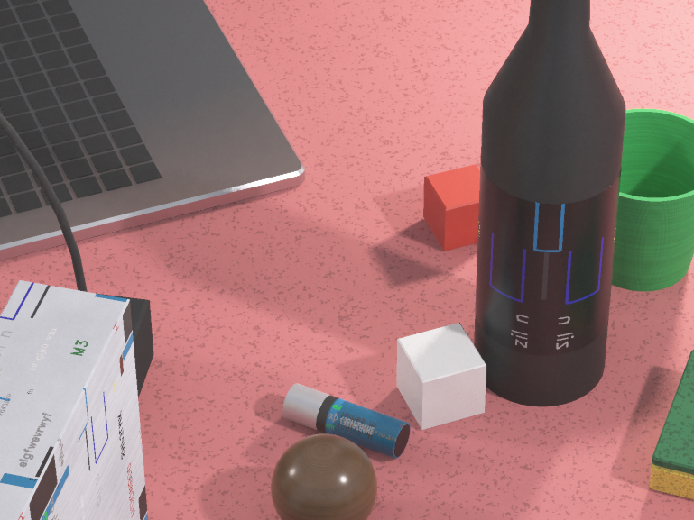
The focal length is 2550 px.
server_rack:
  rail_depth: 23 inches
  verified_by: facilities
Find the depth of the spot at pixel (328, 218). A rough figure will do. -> approximately 62 inches
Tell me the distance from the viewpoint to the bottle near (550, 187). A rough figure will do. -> approximately 53 inches
